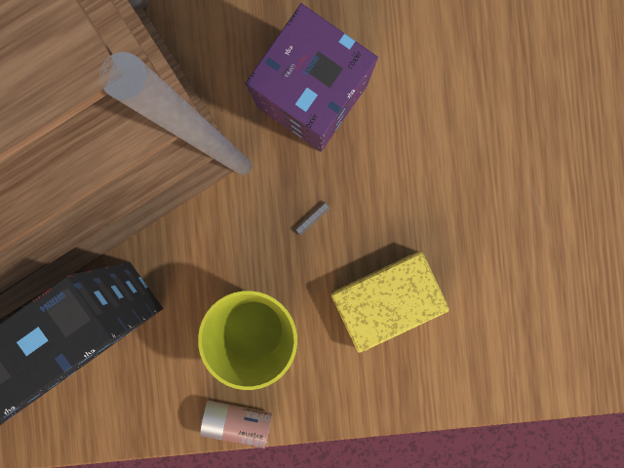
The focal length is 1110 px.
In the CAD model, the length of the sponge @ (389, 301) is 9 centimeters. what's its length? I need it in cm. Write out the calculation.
Physical size = 9.0 cm (your figure)
No estimate is needed, so the answer is 9.0 cm.
